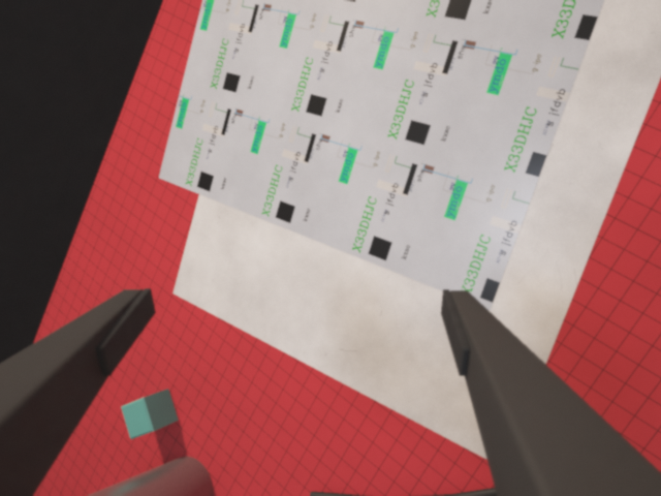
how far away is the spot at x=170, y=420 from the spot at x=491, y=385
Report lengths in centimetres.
Somewhere around 36.1 centimetres.

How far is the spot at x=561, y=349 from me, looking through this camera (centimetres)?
26.8 centimetres from the camera.

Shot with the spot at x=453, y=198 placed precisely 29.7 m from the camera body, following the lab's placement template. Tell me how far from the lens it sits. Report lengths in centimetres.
It looks closer to 29.7 centimetres, so I'd double-check that 29.7 m.

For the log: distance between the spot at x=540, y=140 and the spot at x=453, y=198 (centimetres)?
Around 6.2 centimetres.

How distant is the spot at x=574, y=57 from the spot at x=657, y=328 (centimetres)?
Around 16.1 centimetres, point to point.

